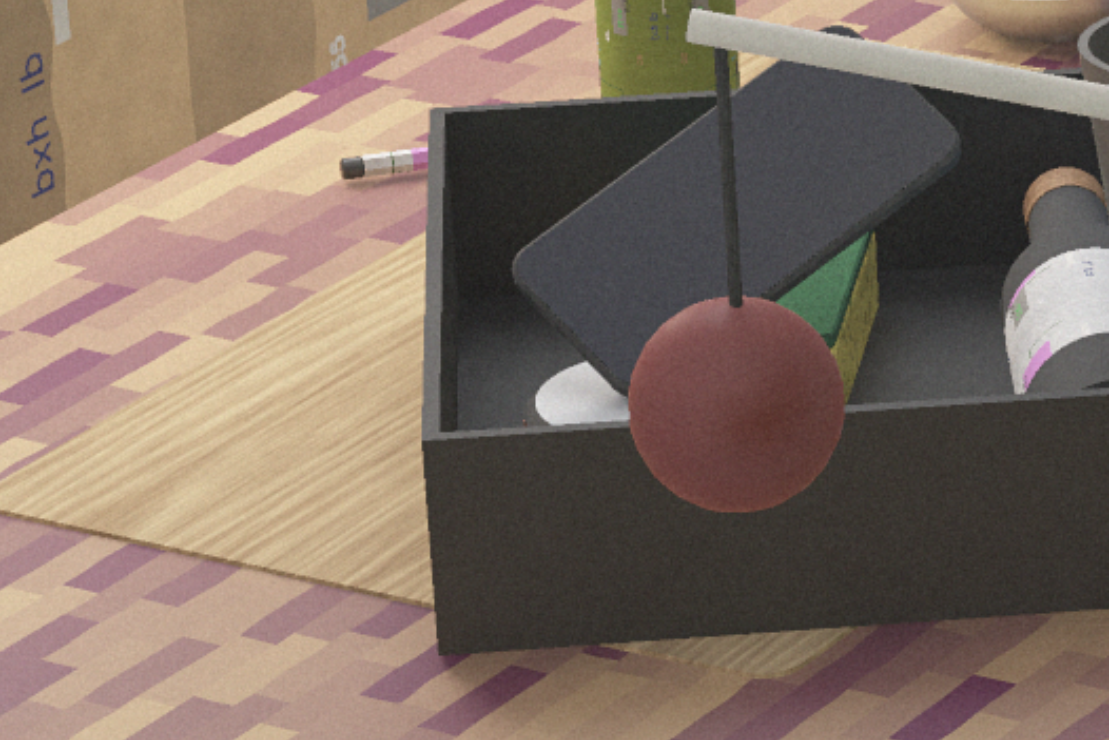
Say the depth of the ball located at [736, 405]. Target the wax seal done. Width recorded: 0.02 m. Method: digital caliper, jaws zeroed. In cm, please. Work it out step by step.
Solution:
True span ≈ 5.8 cm
Opposite edges: (629, 404), (844, 404)
Apparent span = 844 - 629 = 215 px
Focal length ≈ 6610 px
Depth = focal length × true span / apparent span = 6610 × 5.8 / 215 = 178.3 cm
